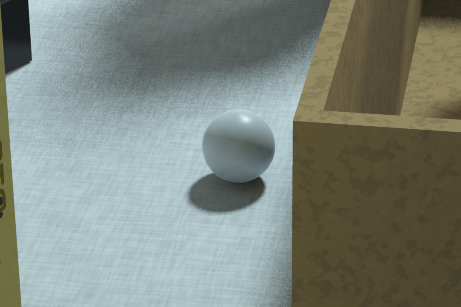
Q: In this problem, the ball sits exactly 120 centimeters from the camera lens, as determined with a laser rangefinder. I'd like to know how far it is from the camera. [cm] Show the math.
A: Depth ≈ 120.0 cm (as stated)
No estimate is needed, so the answer is 120.0 cm.
